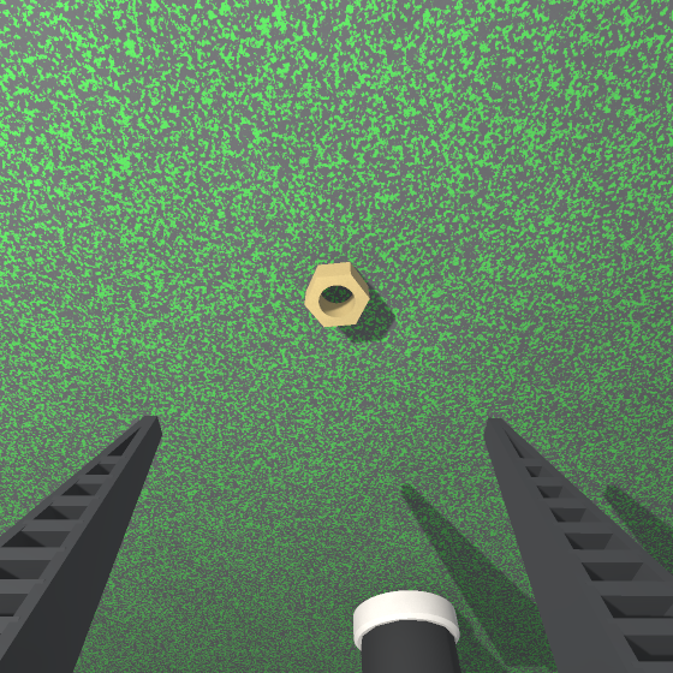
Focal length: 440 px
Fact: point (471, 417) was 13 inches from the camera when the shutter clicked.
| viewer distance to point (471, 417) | 13 inches |
